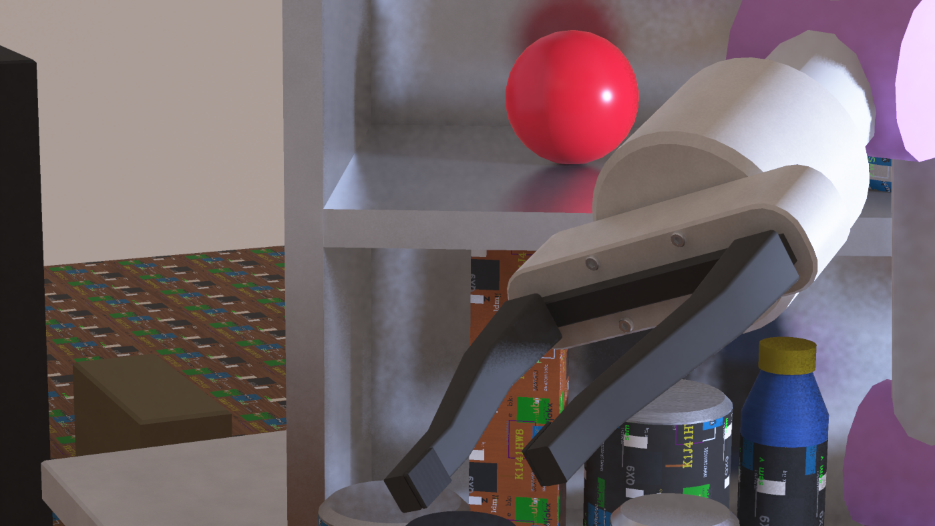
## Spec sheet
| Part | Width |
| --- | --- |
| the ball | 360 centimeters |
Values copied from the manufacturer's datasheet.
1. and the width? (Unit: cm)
360 centimeters can't be right. It looks like about 6.5 centimeters.
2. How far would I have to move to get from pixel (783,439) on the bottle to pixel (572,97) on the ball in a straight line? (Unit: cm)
22.3 centimeters.
